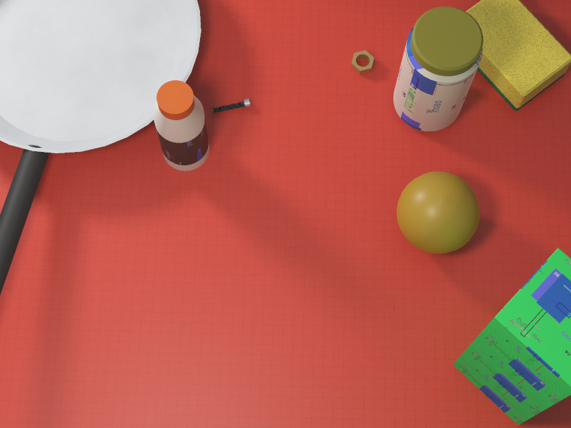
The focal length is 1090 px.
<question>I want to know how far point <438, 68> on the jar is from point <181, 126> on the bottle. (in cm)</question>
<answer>about 21.6 cm</answer>
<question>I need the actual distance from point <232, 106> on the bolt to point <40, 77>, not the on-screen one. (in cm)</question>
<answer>about 18 cm</answer>
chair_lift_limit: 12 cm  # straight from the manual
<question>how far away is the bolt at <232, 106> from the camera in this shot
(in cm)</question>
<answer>about 100.6 cm</answer>
